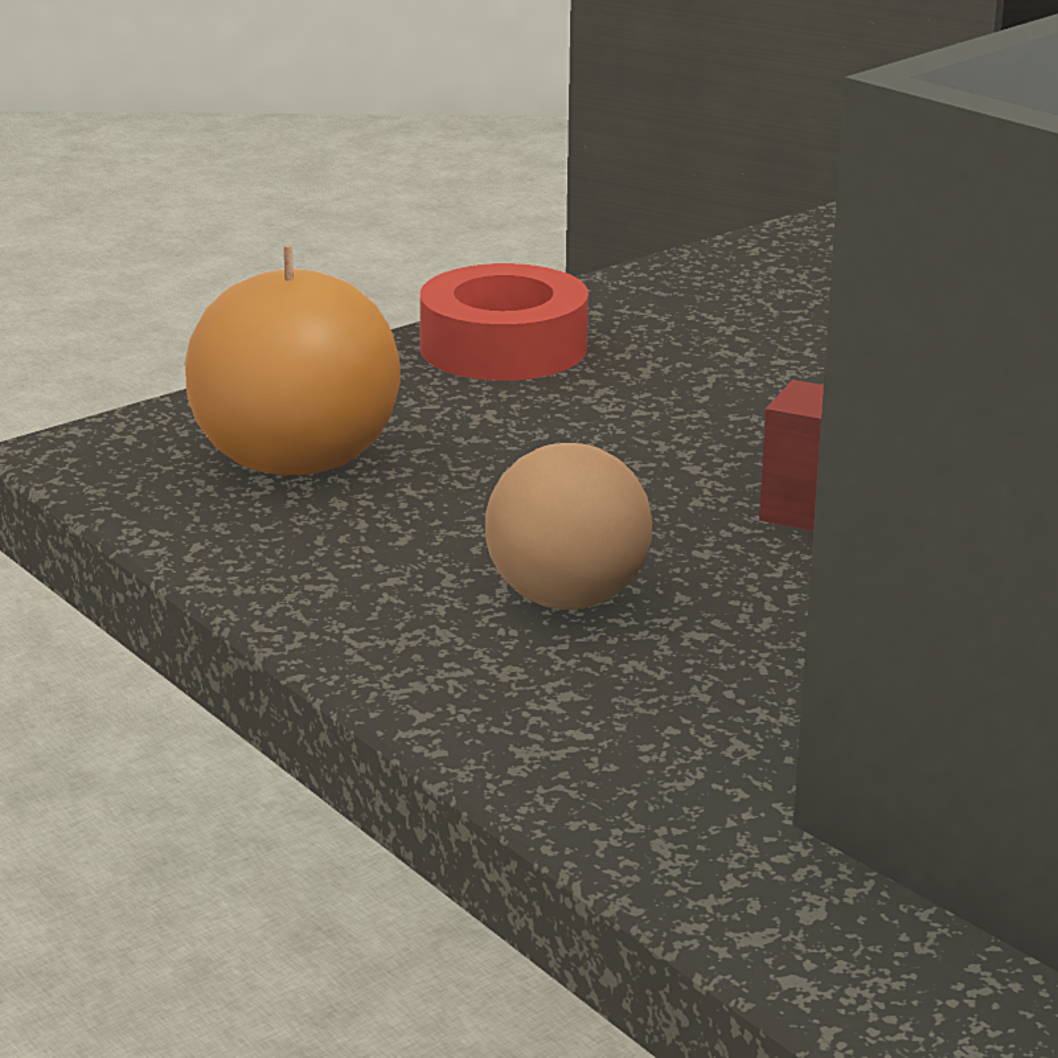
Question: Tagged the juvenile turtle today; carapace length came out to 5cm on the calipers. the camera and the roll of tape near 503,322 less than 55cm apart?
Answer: no

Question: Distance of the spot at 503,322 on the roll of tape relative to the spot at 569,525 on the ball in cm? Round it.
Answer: 17cm

